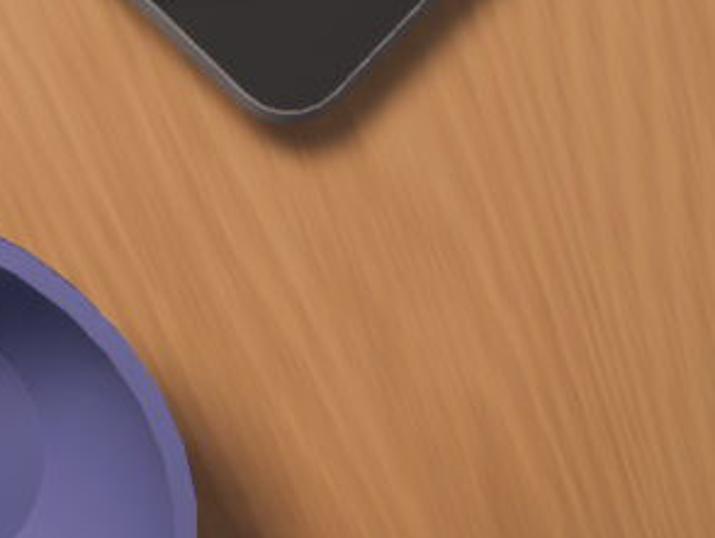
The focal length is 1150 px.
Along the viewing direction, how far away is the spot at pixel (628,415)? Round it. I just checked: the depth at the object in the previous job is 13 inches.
8 inches
